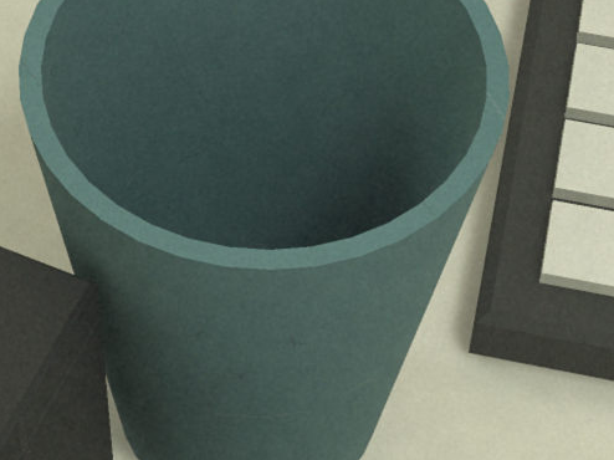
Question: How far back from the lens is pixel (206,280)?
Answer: 220 mm

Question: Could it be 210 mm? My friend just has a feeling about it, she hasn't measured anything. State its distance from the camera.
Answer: 220 mm

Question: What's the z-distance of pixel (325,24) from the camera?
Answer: 266 mm

